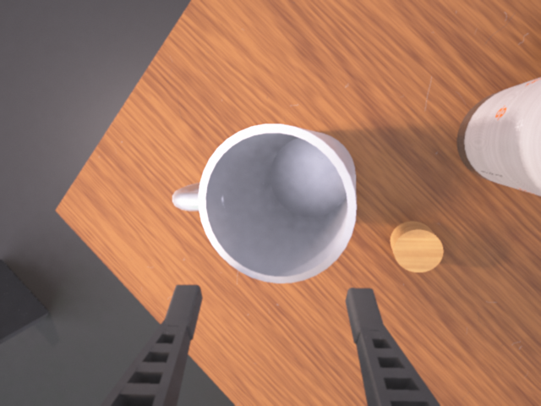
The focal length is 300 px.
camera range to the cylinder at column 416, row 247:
19.3cm
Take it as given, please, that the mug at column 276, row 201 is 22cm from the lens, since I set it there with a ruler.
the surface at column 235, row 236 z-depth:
14.2cm
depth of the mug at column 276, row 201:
22cm
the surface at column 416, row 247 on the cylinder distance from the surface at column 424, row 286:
4.3cm
